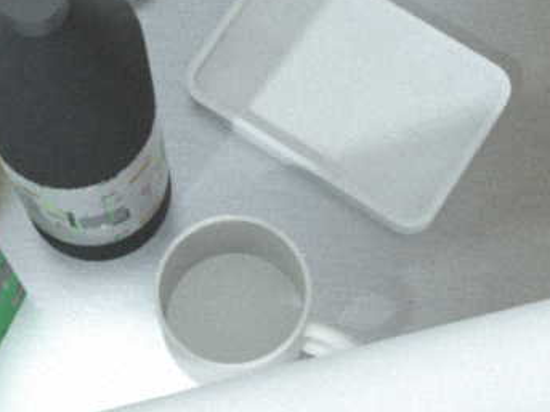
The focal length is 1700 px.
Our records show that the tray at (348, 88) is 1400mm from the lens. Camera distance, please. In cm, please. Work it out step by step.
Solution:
Distance: about 140.0 cm (given)
No estimate is needed, so the answer is 140.0 cm.
